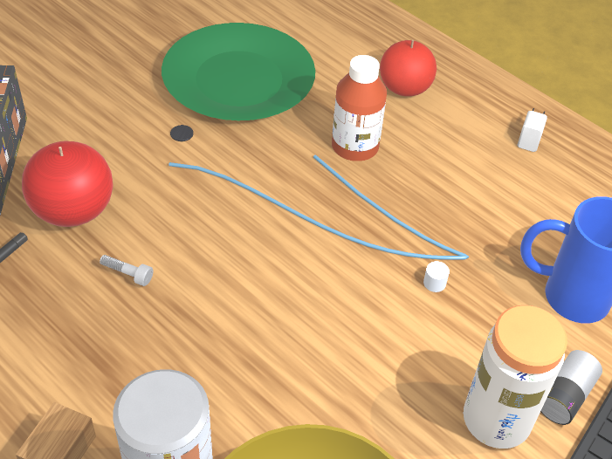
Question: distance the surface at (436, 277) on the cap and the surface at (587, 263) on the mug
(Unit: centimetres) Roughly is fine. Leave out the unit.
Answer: 14

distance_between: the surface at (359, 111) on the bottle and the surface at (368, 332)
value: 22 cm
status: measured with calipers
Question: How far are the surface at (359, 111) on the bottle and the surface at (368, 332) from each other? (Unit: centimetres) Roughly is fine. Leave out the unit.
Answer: 22

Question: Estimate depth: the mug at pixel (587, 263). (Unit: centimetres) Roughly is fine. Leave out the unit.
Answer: 74

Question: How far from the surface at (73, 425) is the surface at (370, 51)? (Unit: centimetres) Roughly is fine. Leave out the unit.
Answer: 55

